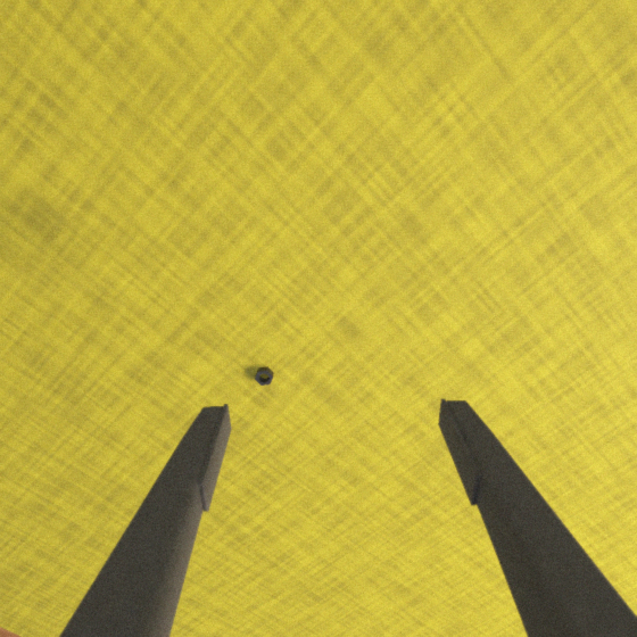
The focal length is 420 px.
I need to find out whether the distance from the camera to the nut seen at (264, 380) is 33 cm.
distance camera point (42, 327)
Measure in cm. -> Approximately 23.8 cm.
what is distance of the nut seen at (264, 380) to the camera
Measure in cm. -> Approximately 25.2 cm.
